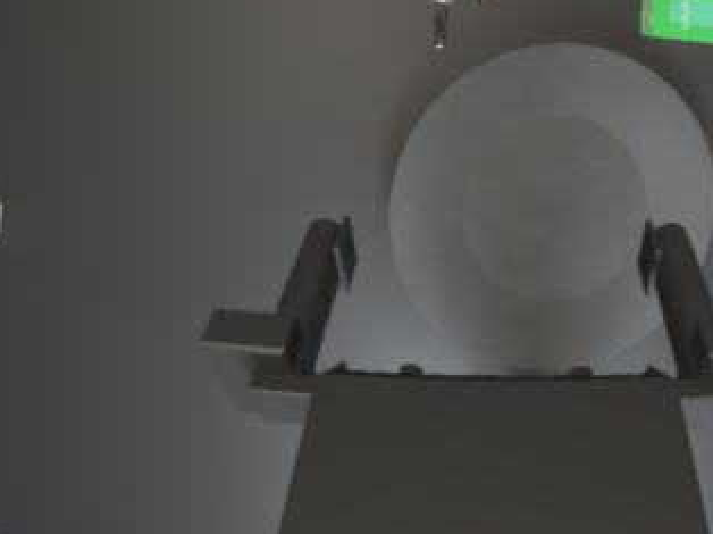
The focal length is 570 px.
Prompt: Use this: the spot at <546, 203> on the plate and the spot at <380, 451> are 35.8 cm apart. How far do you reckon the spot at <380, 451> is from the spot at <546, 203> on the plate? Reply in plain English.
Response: The Euclidean distance from the spot at <546, 203> on the plate to the spot at <380, 451> measures 35.8 cm.

